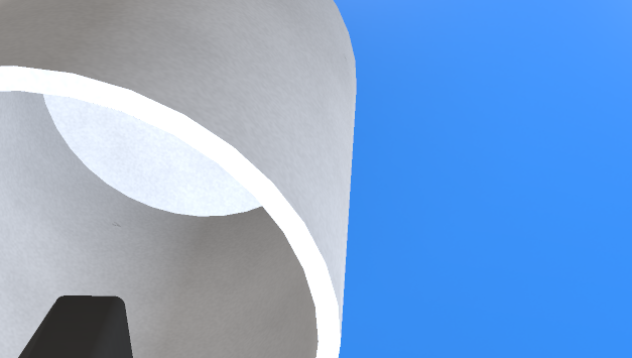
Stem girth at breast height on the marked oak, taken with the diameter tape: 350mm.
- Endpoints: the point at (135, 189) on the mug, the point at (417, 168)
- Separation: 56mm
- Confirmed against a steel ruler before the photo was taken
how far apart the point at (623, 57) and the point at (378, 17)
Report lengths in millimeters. 44mm
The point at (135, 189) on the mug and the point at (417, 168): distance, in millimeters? 56mm
